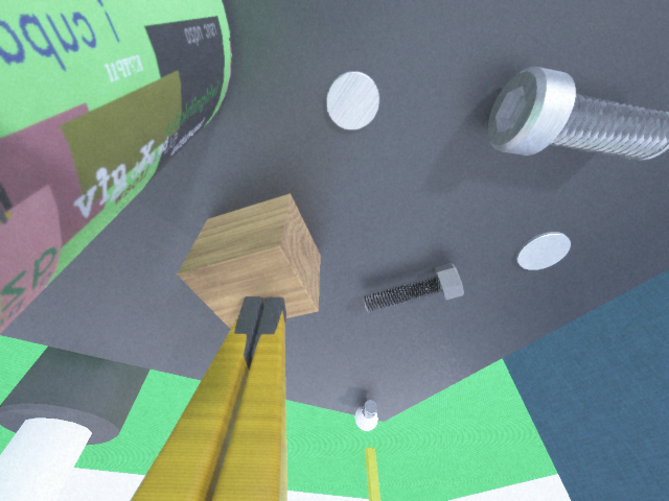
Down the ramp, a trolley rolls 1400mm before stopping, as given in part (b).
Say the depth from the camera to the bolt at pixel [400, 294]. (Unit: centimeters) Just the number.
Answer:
15.6
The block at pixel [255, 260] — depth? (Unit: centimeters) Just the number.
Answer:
10.2
